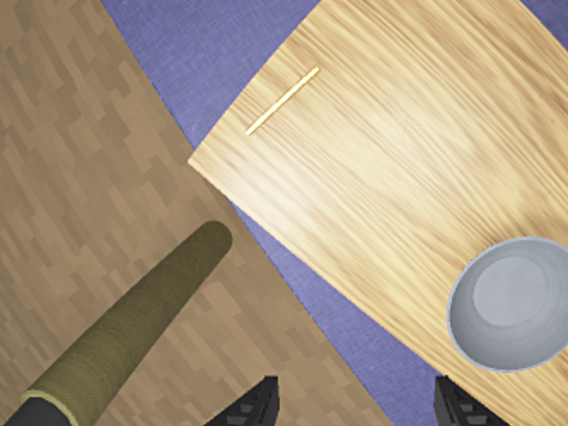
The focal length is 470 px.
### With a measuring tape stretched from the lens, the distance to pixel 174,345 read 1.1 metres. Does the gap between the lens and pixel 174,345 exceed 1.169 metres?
no

